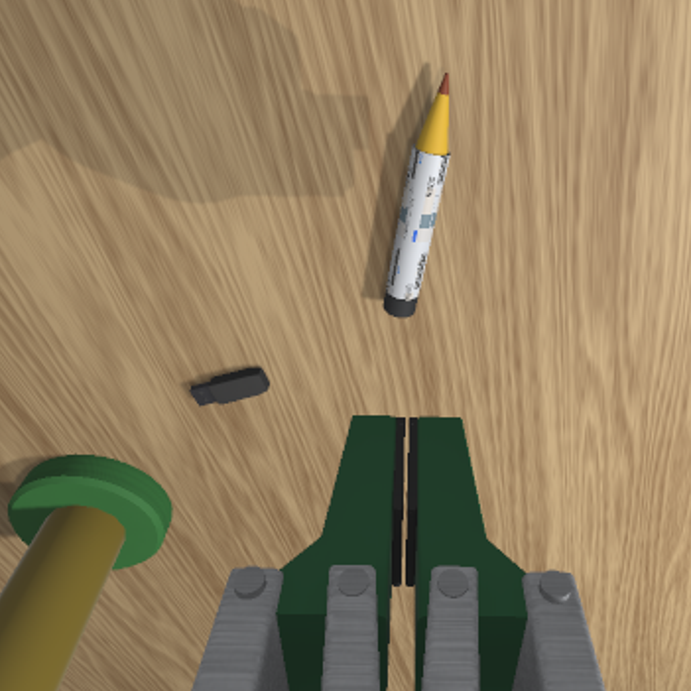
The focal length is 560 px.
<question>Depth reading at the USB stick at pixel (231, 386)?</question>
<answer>311 millimeters.</answer>
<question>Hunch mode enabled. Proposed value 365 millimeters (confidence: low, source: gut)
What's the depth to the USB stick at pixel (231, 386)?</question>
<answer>311 millimeters.</answer>
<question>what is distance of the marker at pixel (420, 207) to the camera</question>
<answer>238 millimeters.</answer>
